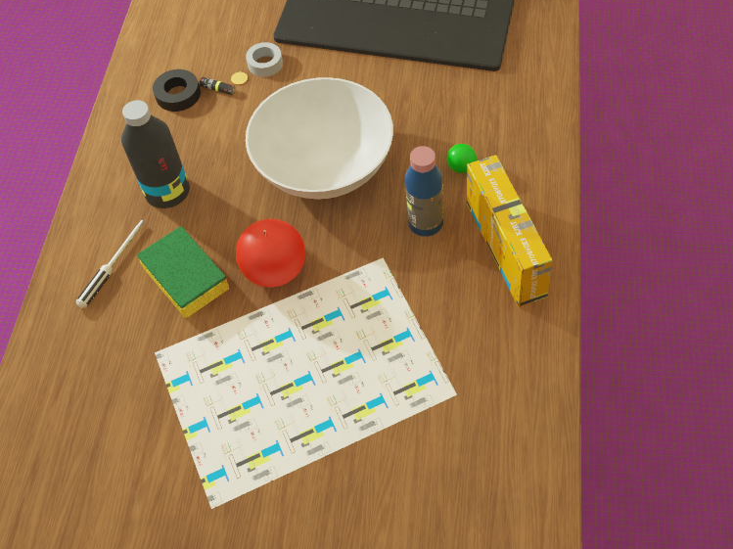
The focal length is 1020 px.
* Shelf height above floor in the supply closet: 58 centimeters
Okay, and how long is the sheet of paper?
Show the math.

Depth ≈ 119.9 cm
Edges: (183, 430), (417, 321)
Size in pixels = sqrt((417 - 183)^2 + (430 - 321)^2) = 258 px
Actual size = depth * size in pixels / focal length = 119.9 * 258 / 1020 = 30.3 cm
